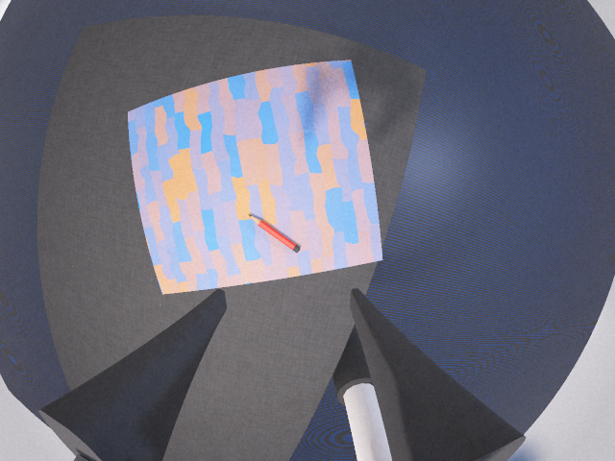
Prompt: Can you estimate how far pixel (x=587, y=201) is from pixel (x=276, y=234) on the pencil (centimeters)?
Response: About 282.3 cm.

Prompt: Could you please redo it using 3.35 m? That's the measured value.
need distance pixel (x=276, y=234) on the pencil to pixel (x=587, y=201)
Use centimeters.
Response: 335 cm.

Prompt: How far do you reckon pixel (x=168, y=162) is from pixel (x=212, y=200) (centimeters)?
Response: About 11.3 cm.

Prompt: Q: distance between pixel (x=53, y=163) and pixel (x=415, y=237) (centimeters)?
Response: About 169.1 cm.

